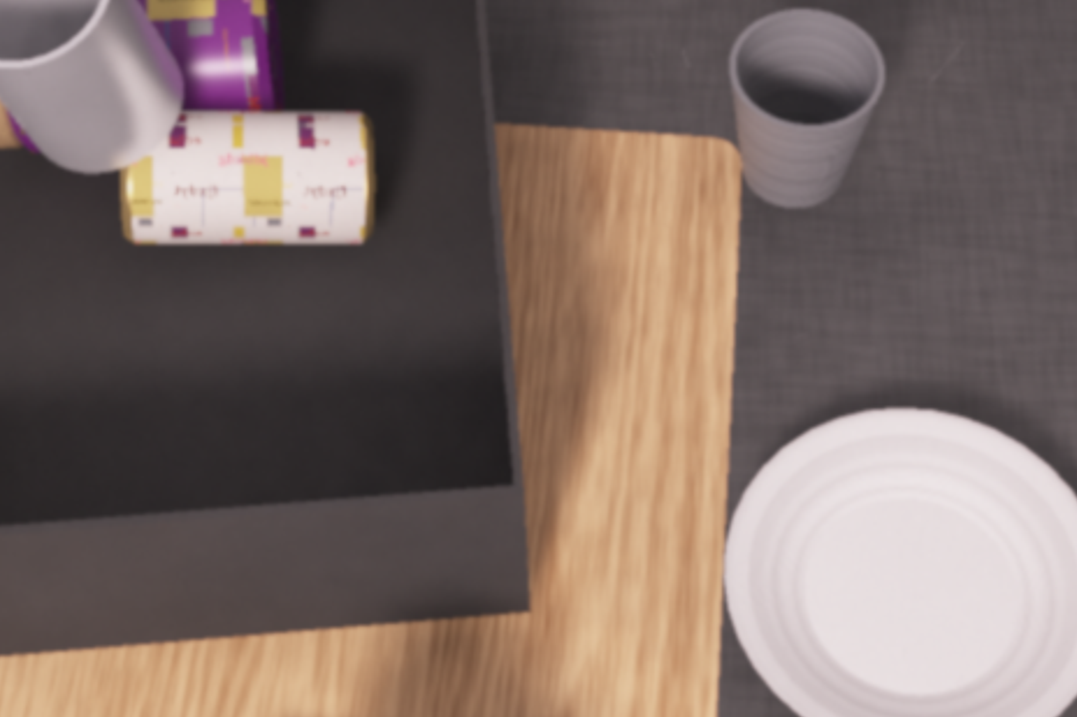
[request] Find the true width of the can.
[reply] approx. 2.5 in
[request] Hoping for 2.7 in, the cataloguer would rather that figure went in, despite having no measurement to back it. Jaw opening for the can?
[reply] approx. 2.5 in
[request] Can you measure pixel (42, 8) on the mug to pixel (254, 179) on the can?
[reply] approx. 5 in
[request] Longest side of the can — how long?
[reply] approx. 4.7 in
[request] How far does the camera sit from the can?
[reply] approx. 39 in
